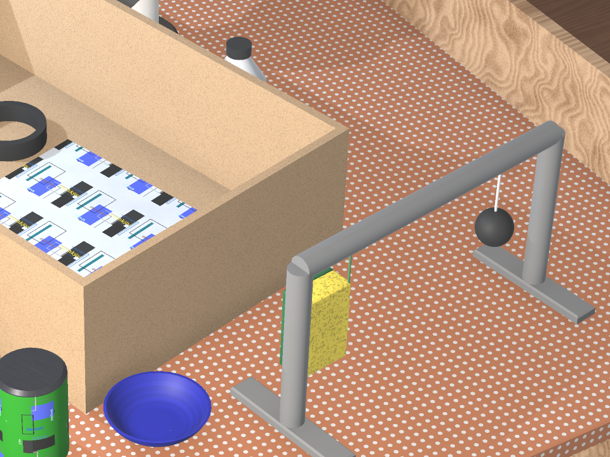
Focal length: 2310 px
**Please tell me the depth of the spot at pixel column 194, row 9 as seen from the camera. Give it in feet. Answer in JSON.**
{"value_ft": 10}

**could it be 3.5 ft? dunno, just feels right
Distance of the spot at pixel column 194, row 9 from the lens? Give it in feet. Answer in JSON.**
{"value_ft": 10}

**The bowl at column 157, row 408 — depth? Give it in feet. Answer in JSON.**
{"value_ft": 7.9}

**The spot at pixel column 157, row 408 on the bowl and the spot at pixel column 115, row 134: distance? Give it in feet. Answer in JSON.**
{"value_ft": 1.7}

